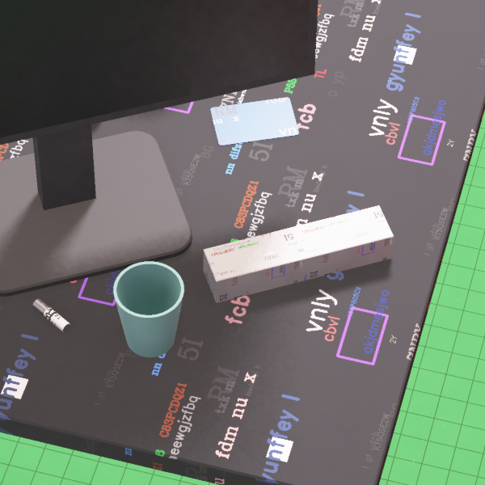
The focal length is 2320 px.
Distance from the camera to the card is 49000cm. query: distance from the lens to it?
That 49000cm doesn't fit this picture. I'd estimate 245cm.
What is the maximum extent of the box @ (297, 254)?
19cm
